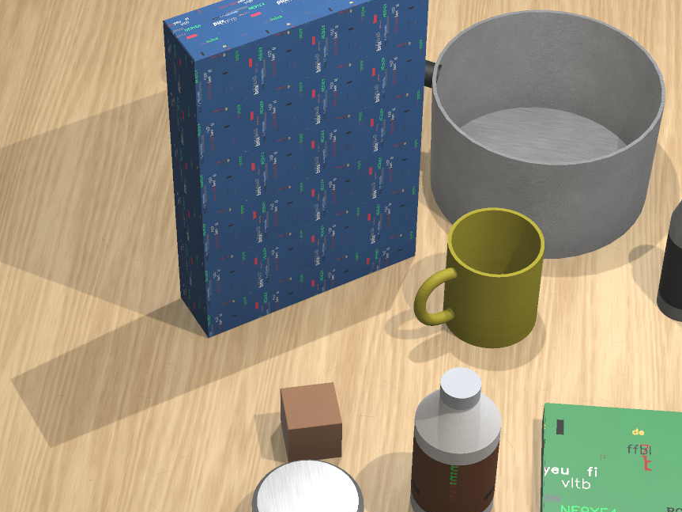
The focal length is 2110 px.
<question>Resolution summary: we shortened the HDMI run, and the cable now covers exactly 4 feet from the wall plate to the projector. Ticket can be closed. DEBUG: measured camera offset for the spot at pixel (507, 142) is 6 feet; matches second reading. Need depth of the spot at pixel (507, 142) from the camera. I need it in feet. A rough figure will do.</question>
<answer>6 feet.</answer>
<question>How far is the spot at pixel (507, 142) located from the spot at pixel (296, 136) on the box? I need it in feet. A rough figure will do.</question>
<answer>1 foot.</answer>
